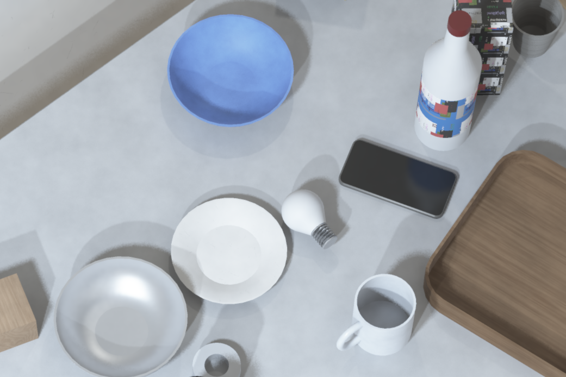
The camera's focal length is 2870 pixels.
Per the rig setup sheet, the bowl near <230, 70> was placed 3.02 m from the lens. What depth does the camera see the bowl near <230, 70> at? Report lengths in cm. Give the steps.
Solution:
Distance from the camera = 302.0 cm (as stated)
No estimate is needed, so the answer is 302.0 cm.
